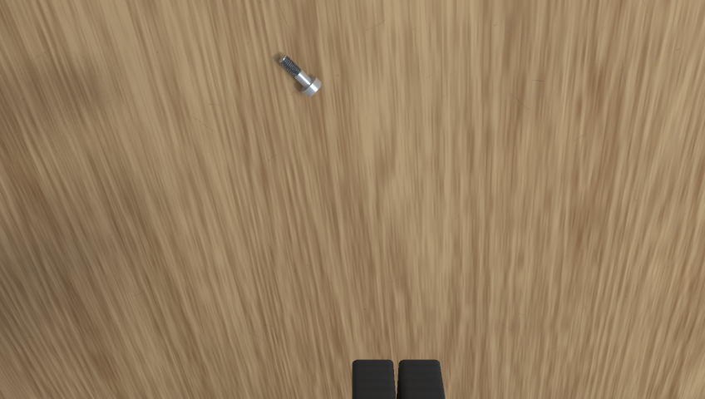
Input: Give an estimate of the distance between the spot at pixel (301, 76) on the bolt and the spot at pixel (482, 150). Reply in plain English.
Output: Roughly 3.8 in in a straight line.
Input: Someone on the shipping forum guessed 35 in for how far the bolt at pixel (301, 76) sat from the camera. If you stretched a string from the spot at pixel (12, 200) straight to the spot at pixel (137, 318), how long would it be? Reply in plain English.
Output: My estimate is 4 in.
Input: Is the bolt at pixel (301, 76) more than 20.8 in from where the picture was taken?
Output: No.
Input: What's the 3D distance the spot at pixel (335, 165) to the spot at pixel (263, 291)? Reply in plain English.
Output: Looks like 3.9 in.
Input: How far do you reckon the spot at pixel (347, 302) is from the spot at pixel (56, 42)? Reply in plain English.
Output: My estimate is 8.2 in.
